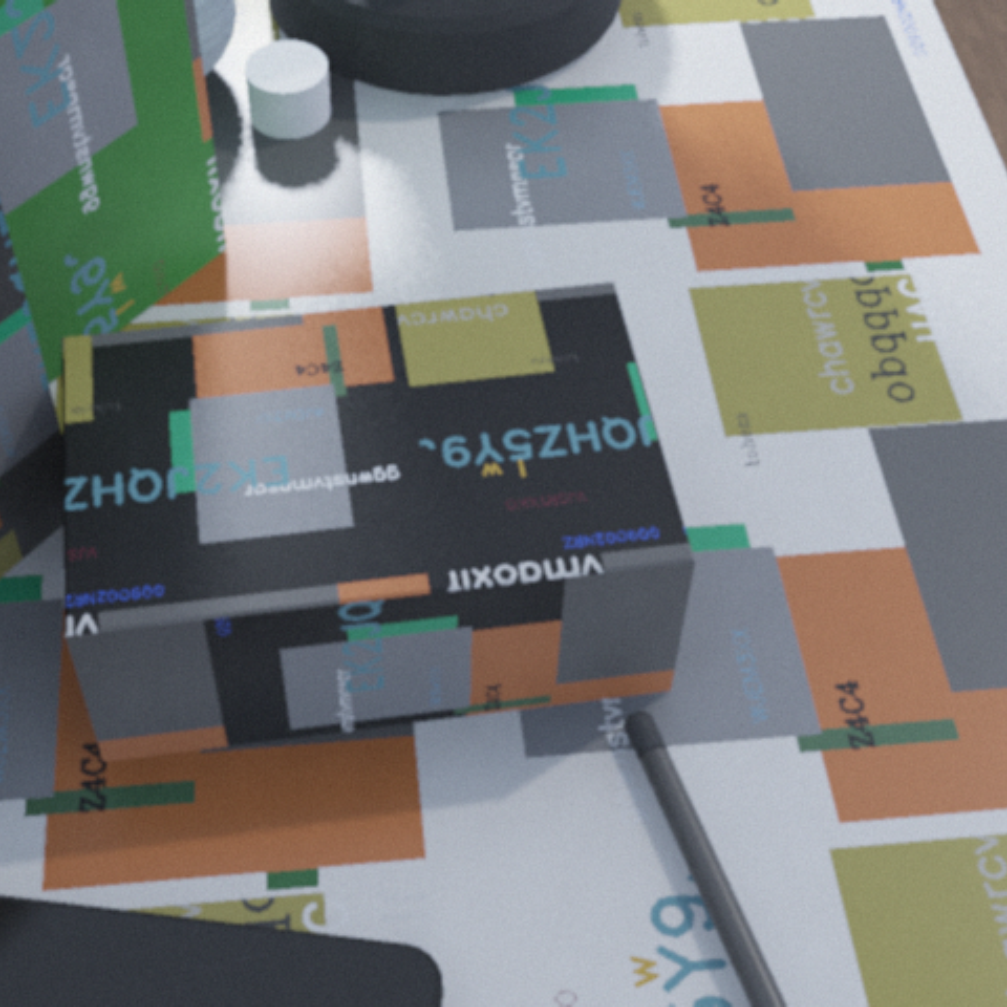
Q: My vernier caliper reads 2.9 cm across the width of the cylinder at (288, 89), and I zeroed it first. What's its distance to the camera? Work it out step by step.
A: Physical span = 2.9 cm (as stated)
Edges: (248, 93), (328, 85)
Span in the image = √((328 − 248)² + (93 − 85)²) = 80 px
Focal length ≈ 1740 px
Depth = focal length × physical span / span in the image = 1740 × 2.9 / 80 = 63.1 cm
